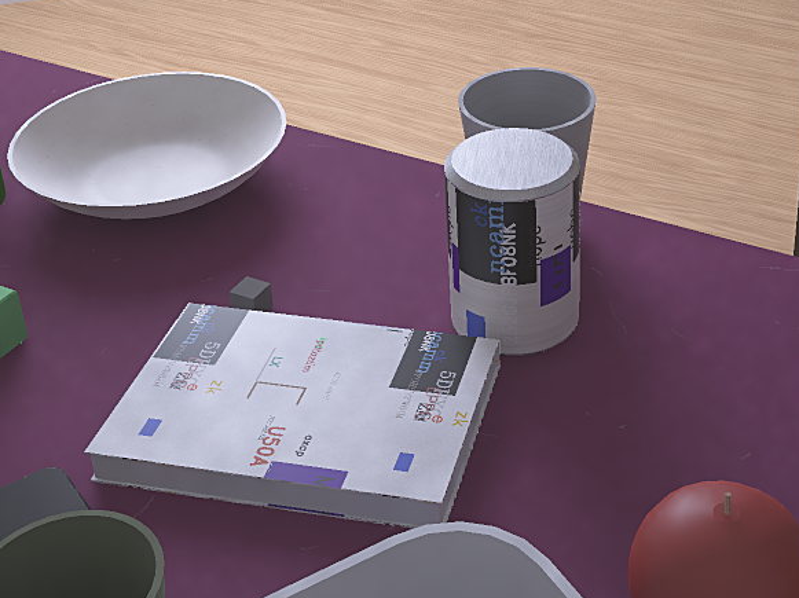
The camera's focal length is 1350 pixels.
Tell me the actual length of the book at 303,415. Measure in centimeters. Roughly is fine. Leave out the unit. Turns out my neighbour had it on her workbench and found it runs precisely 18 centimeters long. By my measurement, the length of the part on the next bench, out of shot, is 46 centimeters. 18
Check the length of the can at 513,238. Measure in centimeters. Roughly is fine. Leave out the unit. 12
